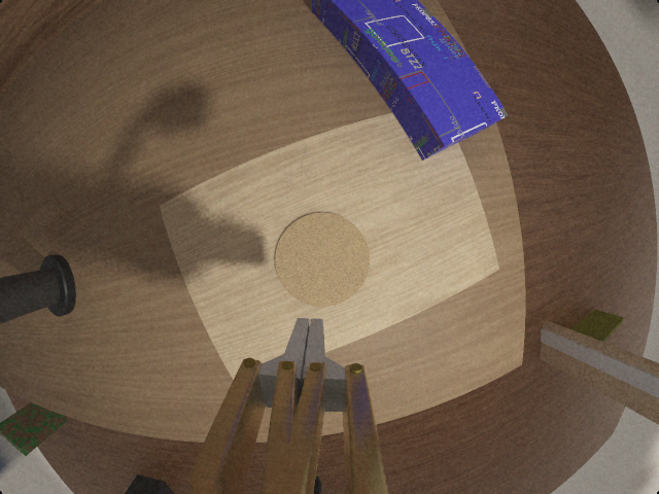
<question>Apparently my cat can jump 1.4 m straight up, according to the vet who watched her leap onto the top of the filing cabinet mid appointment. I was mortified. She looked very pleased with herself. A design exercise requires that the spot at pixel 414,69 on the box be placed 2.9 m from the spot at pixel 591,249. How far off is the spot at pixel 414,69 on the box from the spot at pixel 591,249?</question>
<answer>The Euclidean distance from the spot at pixel 414,69 on the box to the spot at pixel 591,249 measures 2.097 m.</answer>
